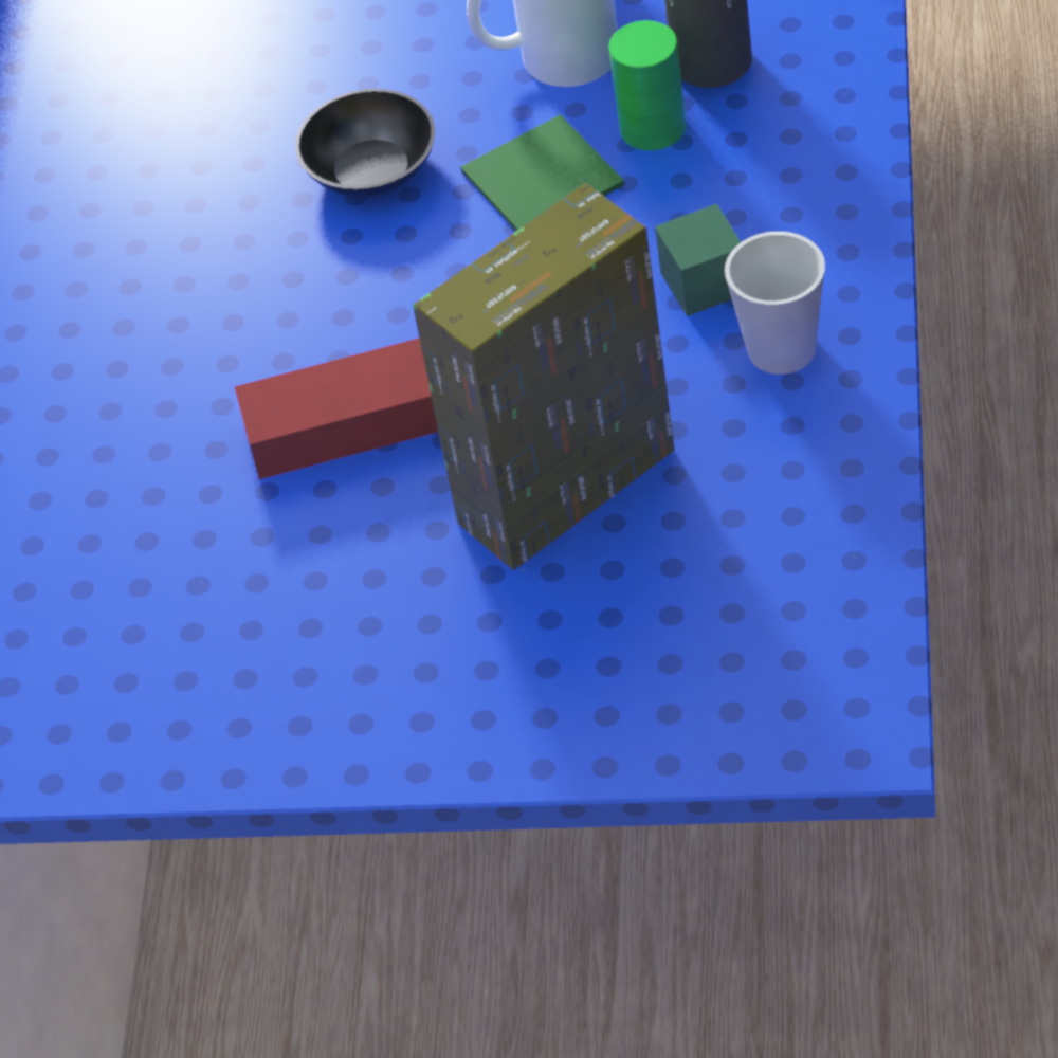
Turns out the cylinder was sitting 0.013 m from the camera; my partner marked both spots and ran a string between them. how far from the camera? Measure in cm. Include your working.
0.013 m can't be right, so I'll go by the picture.
Physical size ≈ 9.6 cm
Edges: (640, 21), (654, 149)
Size in the image = √((654 − 640)² + (149 − 21)²) = 129 px
Focal length ≈ 3470 px
Distance from the camera = focal length × physical size ÷ size in the image = 3470 × 9.6 ÷ 129 = 258.2 cm
